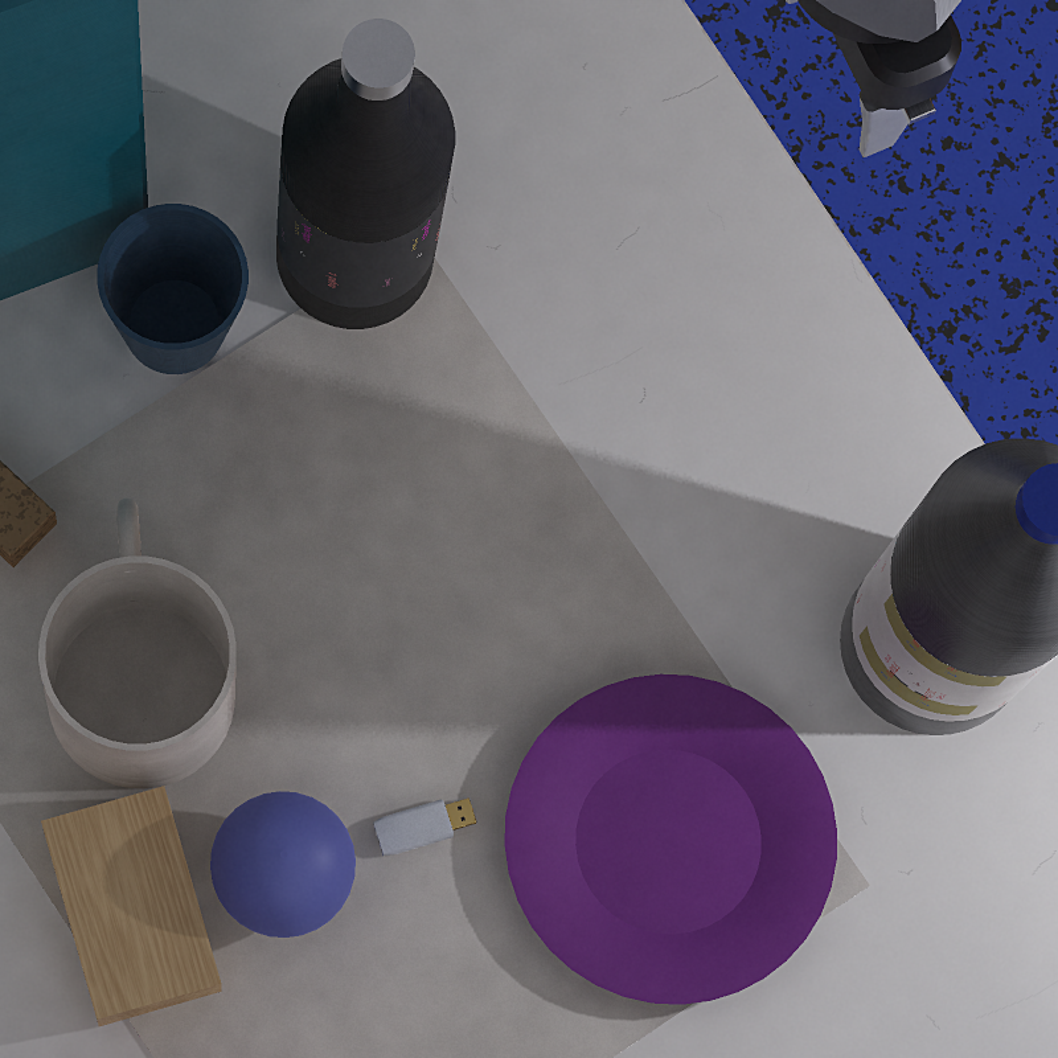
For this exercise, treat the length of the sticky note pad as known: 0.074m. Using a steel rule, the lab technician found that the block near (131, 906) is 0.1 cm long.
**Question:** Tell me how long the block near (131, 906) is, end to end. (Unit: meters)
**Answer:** That 0.1 cm doesn't fit this picture. I'd estimate 0.1m.

